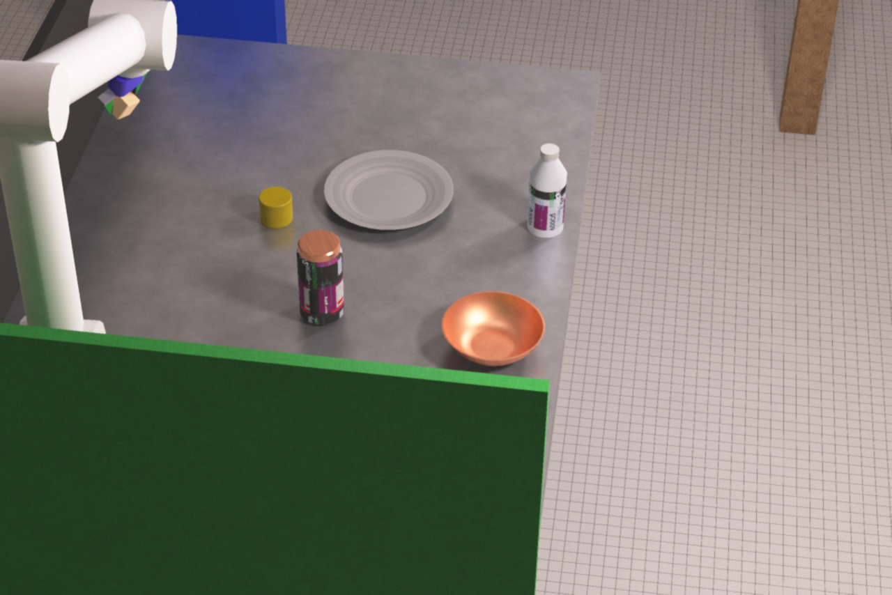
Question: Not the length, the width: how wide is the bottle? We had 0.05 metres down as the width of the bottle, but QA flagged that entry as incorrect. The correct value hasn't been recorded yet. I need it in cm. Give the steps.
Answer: Depth ≈ 301.2 cm
Edge pixels: (529, 189), (565, 191)
Size in pixels = √((565 − 529)² + (191 − 189)²) = 36 px
Focal length ≈ 1850 px
Actual size = depth × size in pixels / focal length = 301.2 × 36 / 1850 = 5.9 cm
